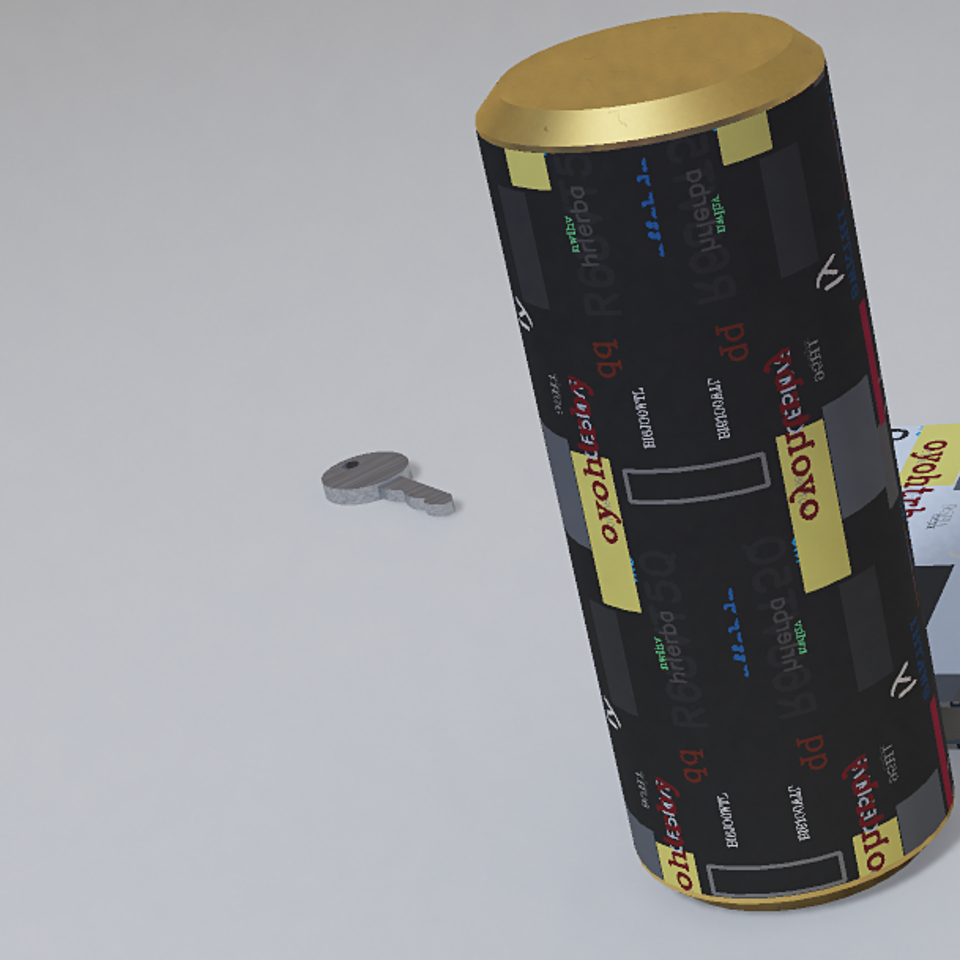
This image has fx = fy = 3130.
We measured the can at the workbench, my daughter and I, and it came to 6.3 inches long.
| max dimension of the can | 6.3 inches |
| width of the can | 2.3 inches |
